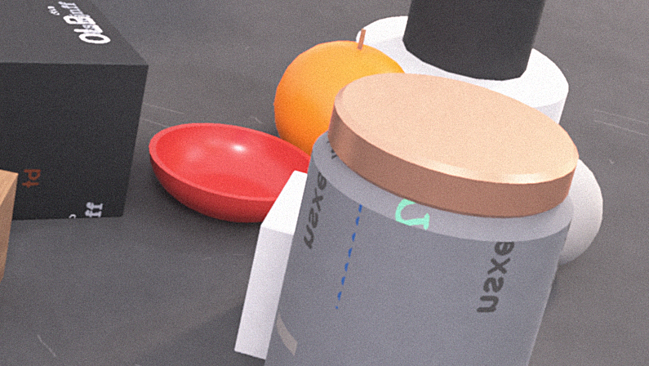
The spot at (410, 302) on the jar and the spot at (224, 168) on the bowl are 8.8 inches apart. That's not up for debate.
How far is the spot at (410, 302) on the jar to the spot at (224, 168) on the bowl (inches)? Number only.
8.8
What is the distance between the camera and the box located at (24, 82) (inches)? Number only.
19.9
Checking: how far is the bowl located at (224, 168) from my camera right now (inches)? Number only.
23.1
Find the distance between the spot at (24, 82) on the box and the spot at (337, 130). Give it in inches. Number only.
6.2
